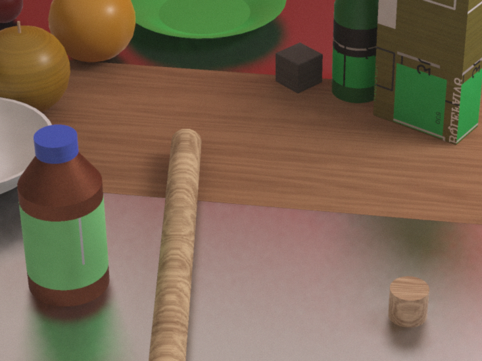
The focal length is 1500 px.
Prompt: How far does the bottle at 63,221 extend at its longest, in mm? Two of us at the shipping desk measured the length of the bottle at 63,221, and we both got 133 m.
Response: It looks closer to 133 millimeters, so I'd double-check that 133 m.

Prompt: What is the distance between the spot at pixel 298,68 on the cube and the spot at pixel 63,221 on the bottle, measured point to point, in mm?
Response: 346 millimeters

